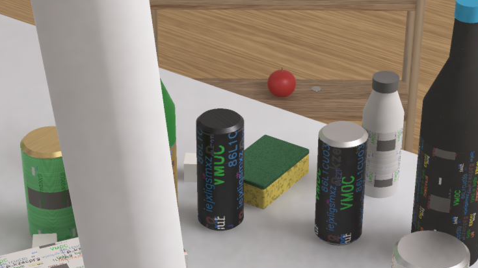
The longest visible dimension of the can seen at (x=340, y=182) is 0.14 m.
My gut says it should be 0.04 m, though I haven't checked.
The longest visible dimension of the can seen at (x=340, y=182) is 0.14 m.
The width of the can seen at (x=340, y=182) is 0.05 m.
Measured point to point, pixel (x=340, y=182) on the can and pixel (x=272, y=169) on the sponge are 0.14 m apart.
